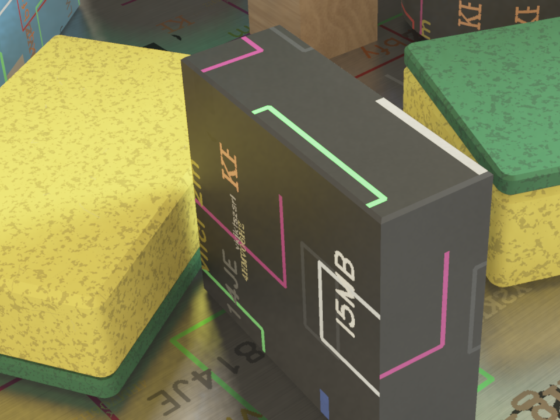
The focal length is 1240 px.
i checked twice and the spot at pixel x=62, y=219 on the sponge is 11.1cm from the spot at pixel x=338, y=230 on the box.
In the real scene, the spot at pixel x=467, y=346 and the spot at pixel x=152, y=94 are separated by 16.6cm, point to point.
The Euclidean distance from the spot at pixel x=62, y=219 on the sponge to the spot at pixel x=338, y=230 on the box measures 11.1cm.
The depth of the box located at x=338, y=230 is 32.4cm.
